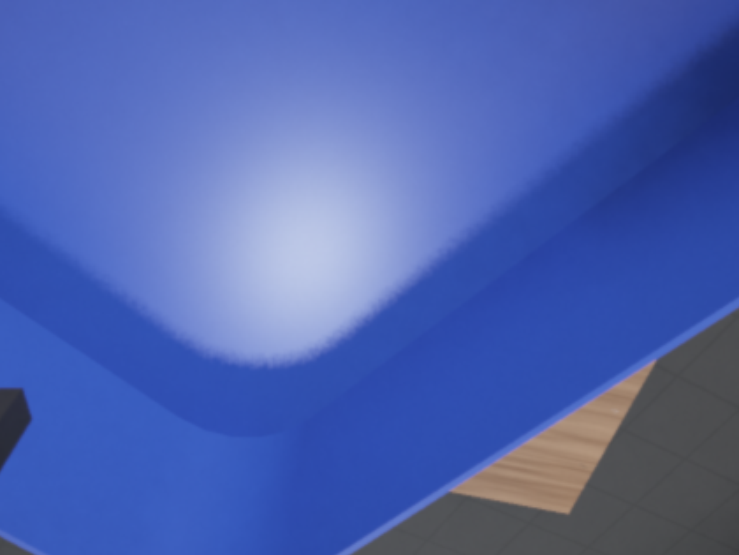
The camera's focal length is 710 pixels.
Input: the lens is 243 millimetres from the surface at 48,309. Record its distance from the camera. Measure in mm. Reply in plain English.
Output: The camera is 243 millimetres from the surface at 48,309.
